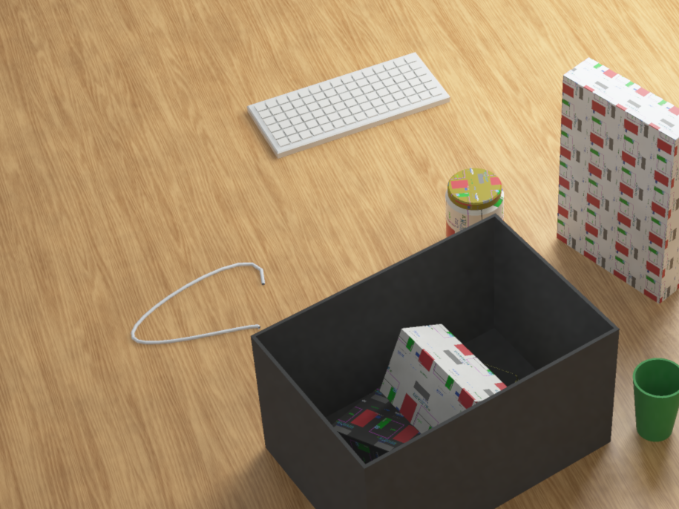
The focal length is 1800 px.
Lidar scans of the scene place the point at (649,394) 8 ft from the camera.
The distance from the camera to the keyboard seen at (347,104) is 10 ft.
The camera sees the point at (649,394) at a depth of 8 ft.
